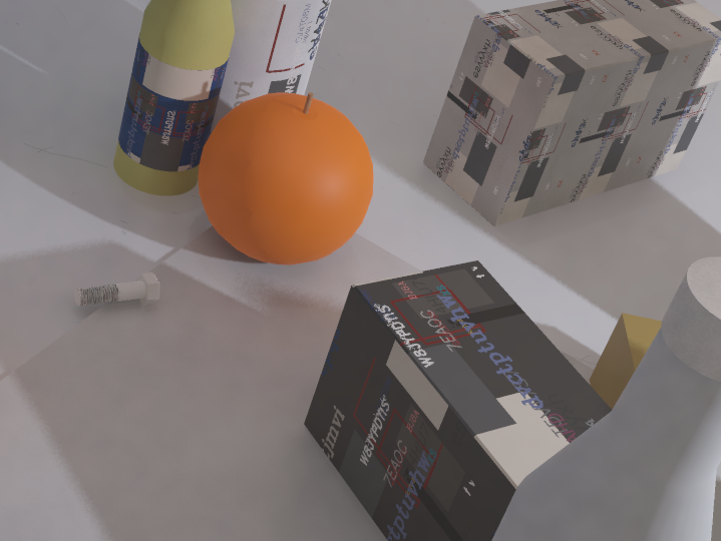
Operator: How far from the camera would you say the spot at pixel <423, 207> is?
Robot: 0.797 m.
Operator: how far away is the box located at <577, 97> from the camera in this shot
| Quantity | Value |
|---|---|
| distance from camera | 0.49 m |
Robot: 0.49 m.
